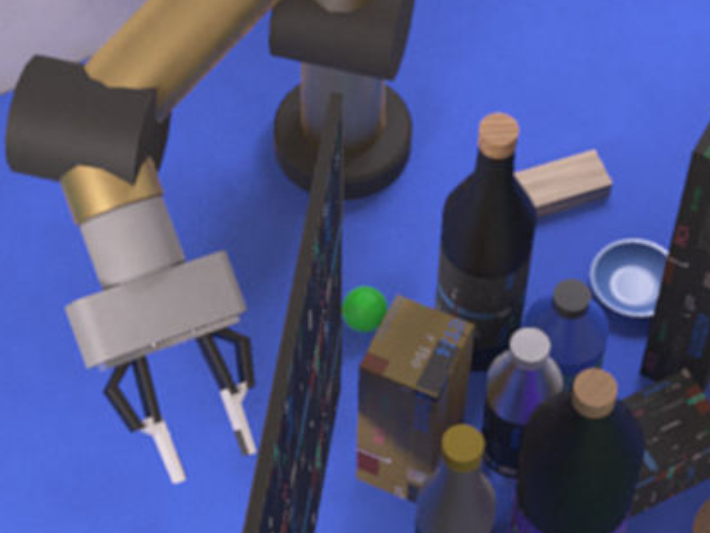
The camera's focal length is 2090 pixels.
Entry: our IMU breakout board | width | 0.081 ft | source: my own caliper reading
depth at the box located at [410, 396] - 5.2 ft.
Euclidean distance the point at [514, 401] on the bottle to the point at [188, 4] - 1.3 ft.
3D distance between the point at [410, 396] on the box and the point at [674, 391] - 0.8 ft.
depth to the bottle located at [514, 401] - 5.4 ft.
